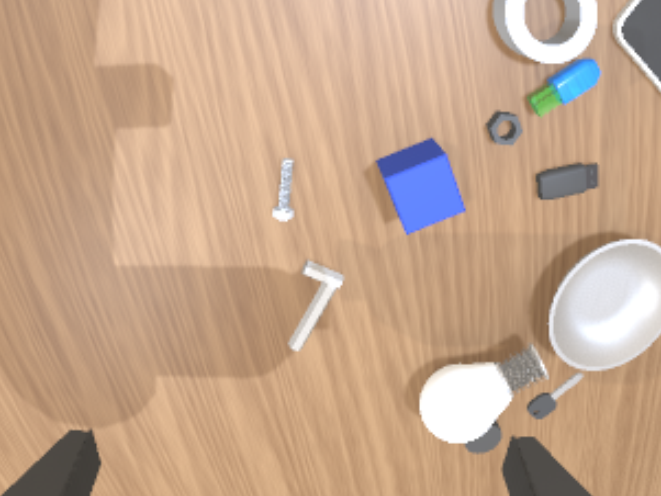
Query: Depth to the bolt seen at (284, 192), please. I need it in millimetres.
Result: 315
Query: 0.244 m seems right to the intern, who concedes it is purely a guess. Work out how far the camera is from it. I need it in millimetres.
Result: 315
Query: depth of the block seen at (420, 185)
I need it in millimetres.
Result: 292
